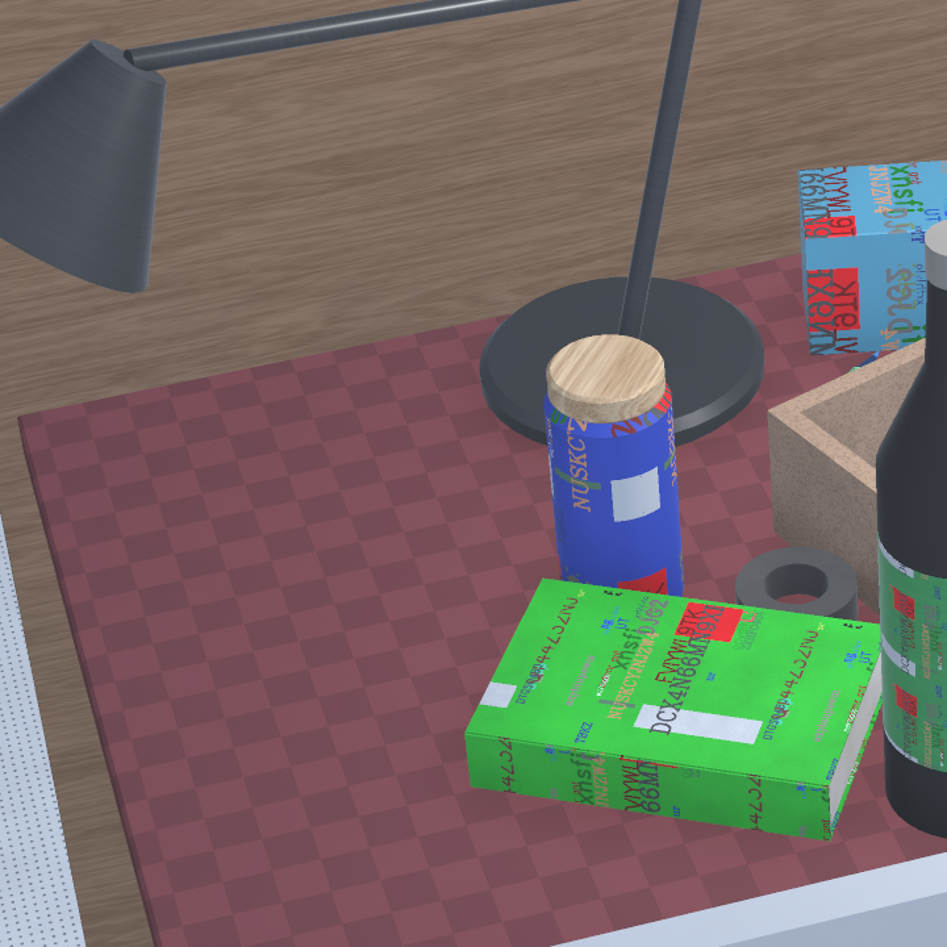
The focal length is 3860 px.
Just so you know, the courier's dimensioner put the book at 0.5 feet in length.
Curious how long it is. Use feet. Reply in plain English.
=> Based on your figure, 0.5 feet.
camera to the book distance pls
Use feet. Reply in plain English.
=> 5 feet from the camera.
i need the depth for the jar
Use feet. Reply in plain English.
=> 5.1 feet from the camera.
